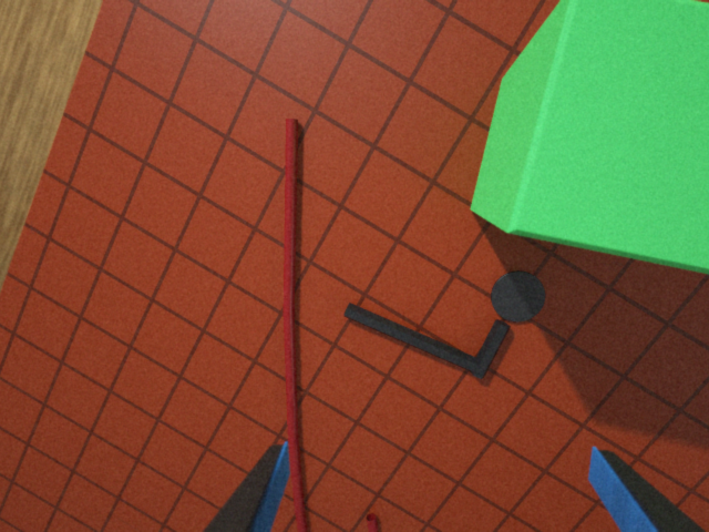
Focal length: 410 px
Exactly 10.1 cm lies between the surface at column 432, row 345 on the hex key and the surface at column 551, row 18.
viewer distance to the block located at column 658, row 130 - 6.5 cm
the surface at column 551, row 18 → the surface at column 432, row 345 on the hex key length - 10.1 cm
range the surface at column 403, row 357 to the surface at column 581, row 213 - 9.4 cm
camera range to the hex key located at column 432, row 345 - 14.2 cm
